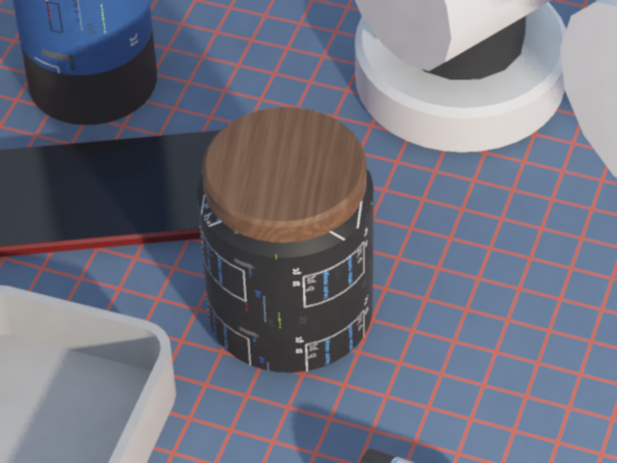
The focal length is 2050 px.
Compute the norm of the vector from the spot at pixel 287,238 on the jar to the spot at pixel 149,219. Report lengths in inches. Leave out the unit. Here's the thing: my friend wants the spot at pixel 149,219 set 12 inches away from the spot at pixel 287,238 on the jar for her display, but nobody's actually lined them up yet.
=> 6.3
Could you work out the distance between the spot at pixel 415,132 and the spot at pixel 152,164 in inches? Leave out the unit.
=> 5.8
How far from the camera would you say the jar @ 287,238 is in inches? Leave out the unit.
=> 38.5
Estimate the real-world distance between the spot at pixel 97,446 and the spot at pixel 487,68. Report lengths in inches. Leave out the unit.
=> 12.1
